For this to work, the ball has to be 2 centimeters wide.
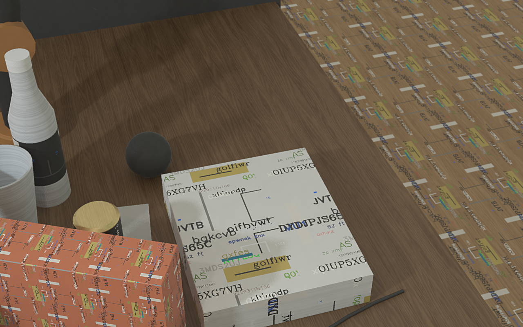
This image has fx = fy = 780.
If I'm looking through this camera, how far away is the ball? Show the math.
Physical span: about 6.5 cm
Edge pixels: (127, 144), (169, 164)
Span in the image = sqrt((169 - 127)^2 + (164 - 144)^2) = 47 px
Depth = focal length * physical span / span in the image = 780 * 6.5 / 47 = 107.9 cm
